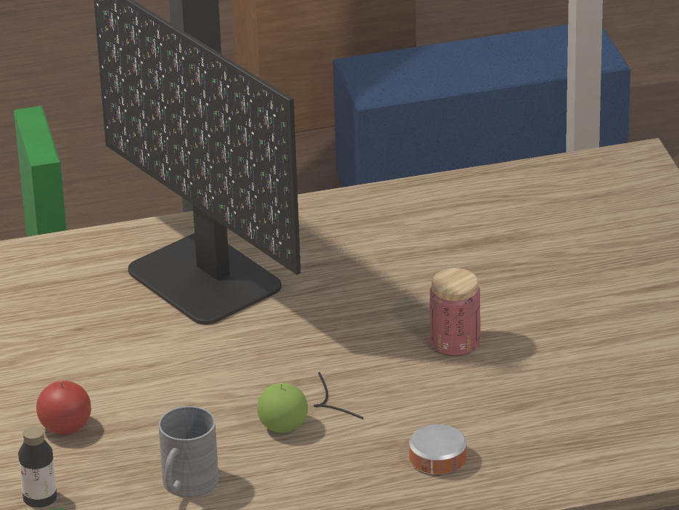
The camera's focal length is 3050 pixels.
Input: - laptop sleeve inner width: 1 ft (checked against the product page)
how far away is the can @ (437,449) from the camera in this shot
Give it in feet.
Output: 14.7
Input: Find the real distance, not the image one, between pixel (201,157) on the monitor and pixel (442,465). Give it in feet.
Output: 2.2
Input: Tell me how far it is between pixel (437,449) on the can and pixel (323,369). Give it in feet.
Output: 1
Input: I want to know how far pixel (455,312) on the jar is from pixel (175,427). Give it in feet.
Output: 1.6
